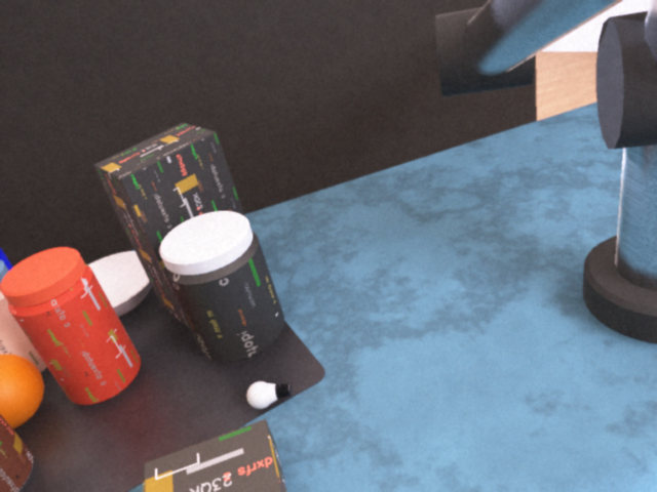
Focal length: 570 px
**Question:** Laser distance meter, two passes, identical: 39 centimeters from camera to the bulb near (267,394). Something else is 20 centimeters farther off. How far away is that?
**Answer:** That would be 59 centimeters.

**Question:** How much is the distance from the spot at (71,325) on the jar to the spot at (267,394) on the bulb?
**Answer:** It comes to 14.5 centimeters.

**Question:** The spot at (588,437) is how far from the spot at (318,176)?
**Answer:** 58.6 centimeters

